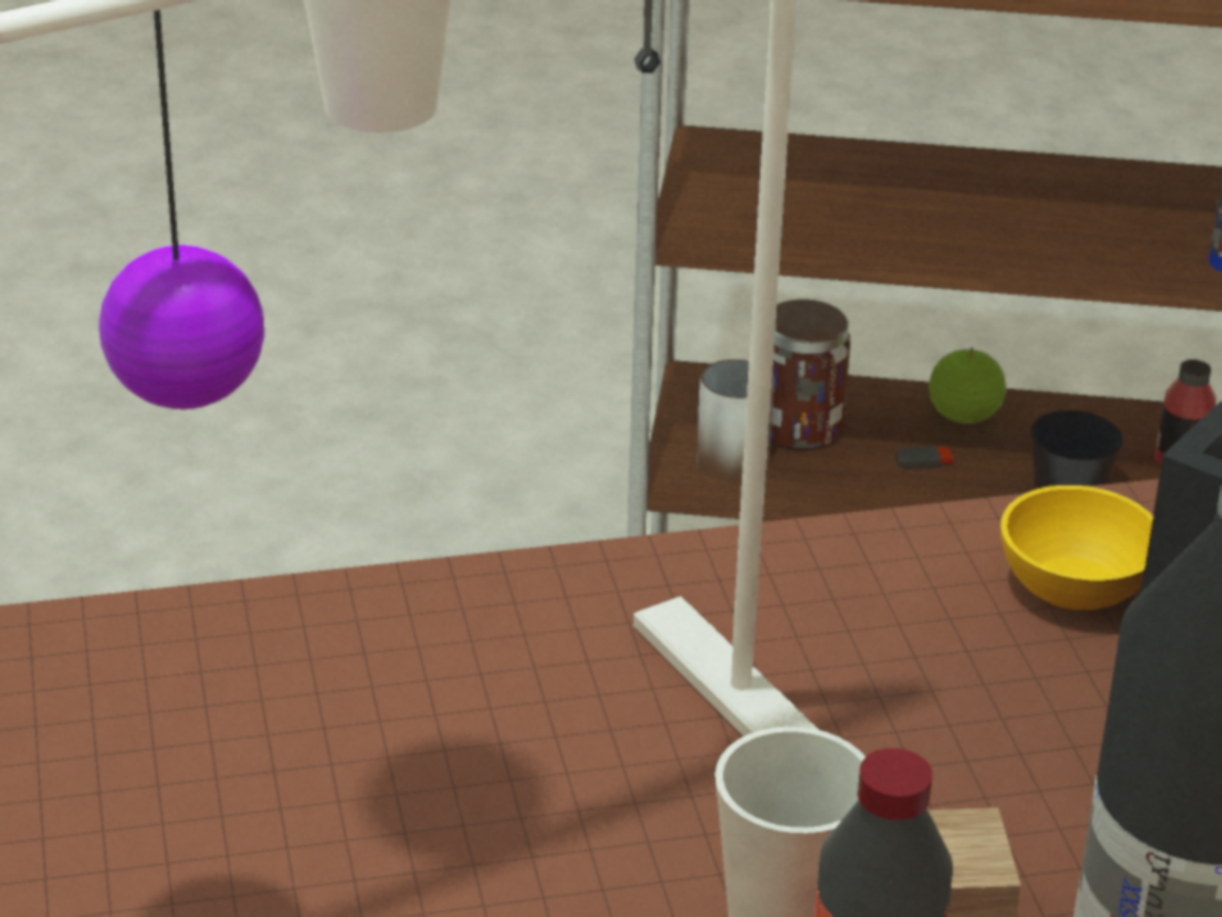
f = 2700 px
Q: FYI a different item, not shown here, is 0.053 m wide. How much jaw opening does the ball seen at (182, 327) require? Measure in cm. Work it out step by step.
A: Distance from the camera ≈ 107.9 cm
Endpoints: (100, 327), (263, 327)
Span in pixels = 263 - 100 = 163 px
True span = distance from the camera · span in pixels / focal length = 107.9 · 163 / 2700 = 6.5 cm
